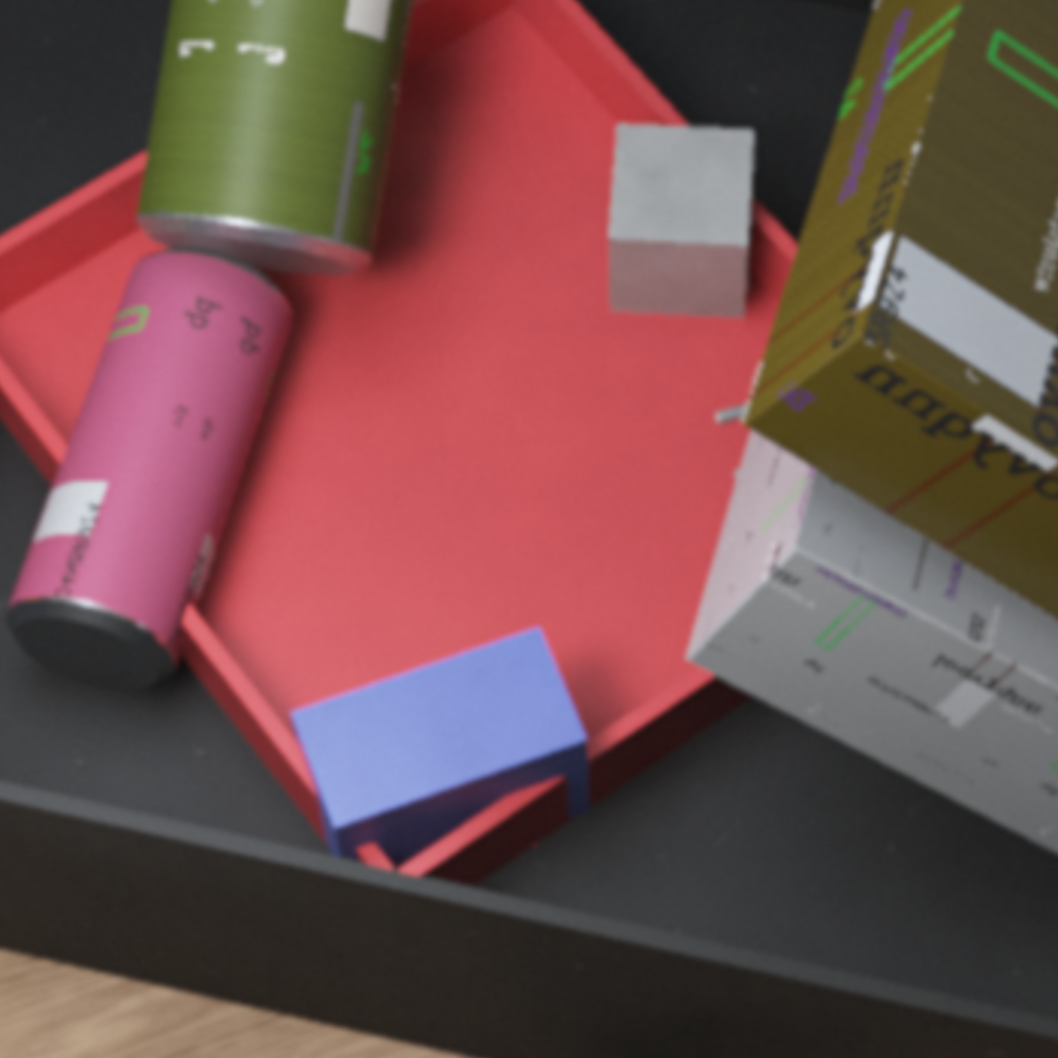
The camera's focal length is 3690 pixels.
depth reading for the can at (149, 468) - 1115 millimetres
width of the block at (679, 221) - 43 millimetres
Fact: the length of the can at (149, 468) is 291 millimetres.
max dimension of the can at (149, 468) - 291 millimetres
